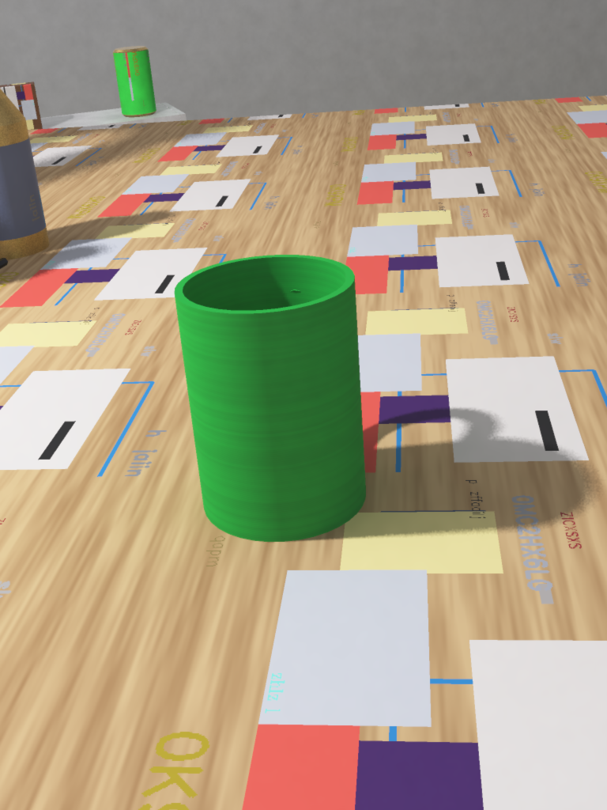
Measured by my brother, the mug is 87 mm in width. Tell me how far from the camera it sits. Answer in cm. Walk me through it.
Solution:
Physical span ≈ 8.7 cm, as given
Endpoints: (190, 404), (360, 392)
Span in the image = √((360 − 190)² + (404 − 392)²) = 170 px
Focal length ≈ 970 px
Depth = focal length × physical span / span in the image = 970 × 8.7 / 170 = 49.6 cm
